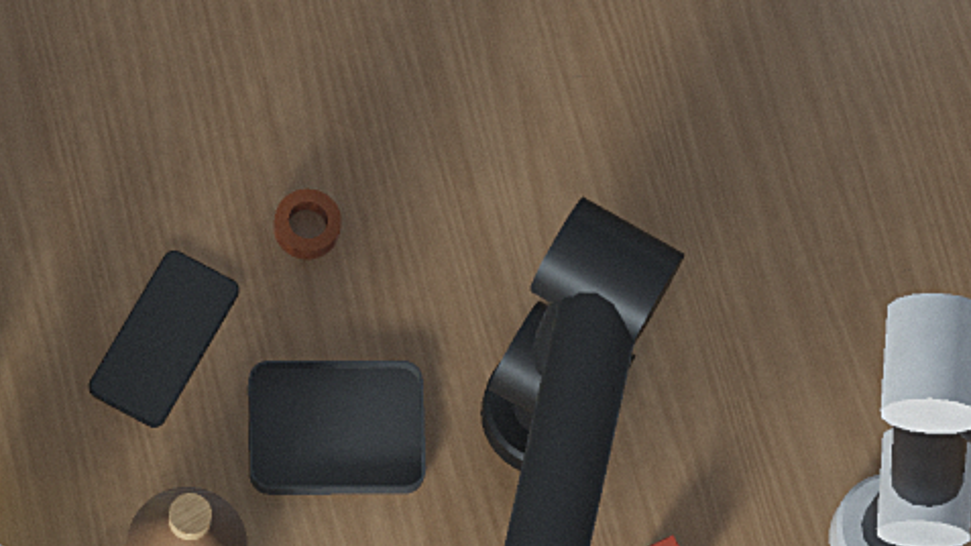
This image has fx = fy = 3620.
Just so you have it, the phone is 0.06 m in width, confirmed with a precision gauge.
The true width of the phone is 0.06 m.
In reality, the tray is 0.12 m wide.
